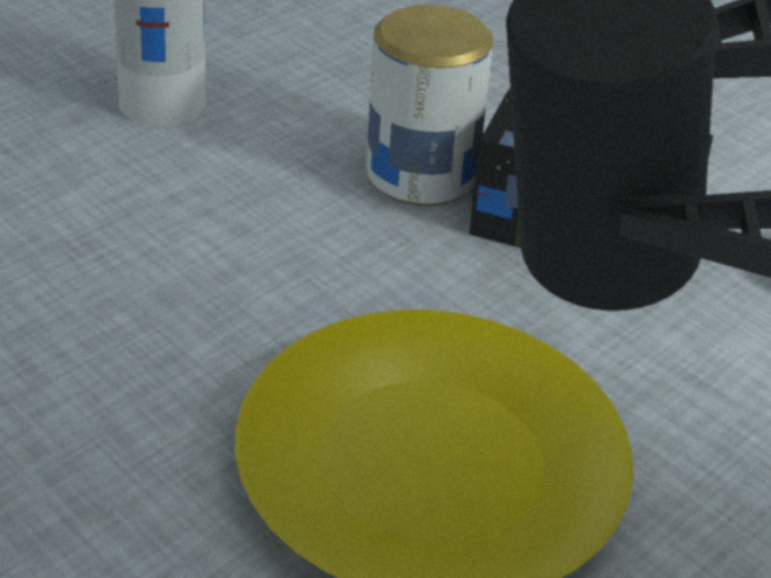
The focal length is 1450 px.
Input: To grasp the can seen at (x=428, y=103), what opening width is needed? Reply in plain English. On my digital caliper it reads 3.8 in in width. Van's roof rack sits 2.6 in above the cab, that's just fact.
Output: 3.8 in wide.
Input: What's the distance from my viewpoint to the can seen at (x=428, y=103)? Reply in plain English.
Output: The depth is 46.8 in.
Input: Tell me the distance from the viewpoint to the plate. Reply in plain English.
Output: It's 39.5 in away.
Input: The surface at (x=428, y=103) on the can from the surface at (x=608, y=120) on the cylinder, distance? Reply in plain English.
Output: I get 30.1 in.
